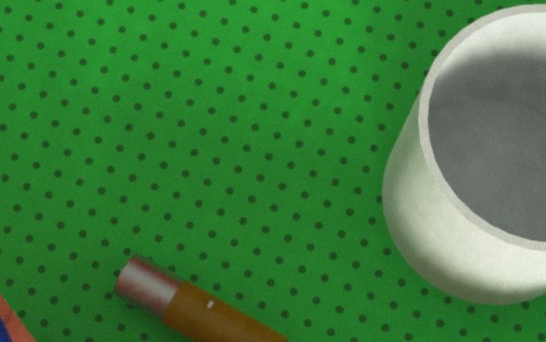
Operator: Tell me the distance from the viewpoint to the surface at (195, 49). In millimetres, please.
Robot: 552 mm
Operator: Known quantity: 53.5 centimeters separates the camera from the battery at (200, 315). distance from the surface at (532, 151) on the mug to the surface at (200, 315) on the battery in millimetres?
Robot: 154 mm
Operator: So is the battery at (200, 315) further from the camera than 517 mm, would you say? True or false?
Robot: true
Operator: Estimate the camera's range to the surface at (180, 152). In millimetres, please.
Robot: 572 mm
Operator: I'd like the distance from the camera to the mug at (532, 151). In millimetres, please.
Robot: 575 mm
